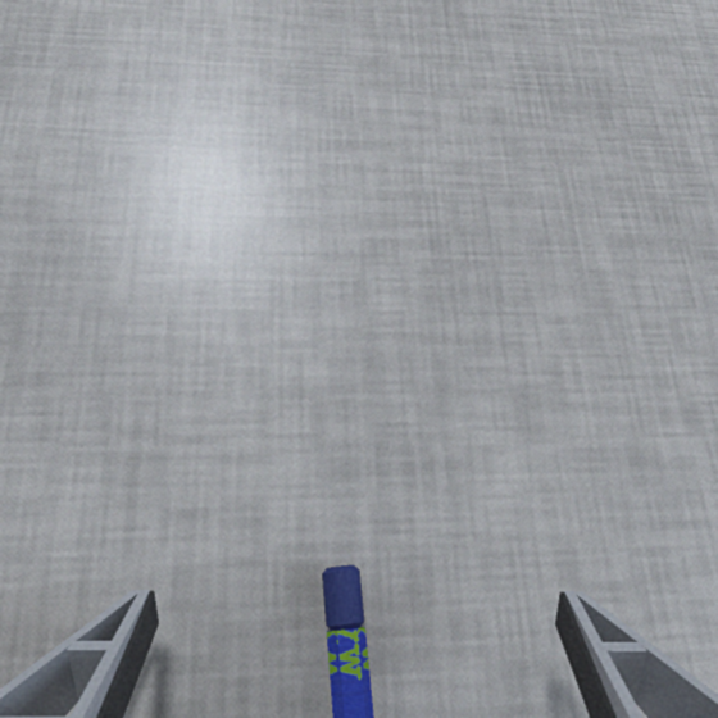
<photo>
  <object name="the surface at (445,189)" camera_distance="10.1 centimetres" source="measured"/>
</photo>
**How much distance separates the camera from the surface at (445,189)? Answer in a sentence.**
The camera is 10.1 centimetres from the surface at (445,189).

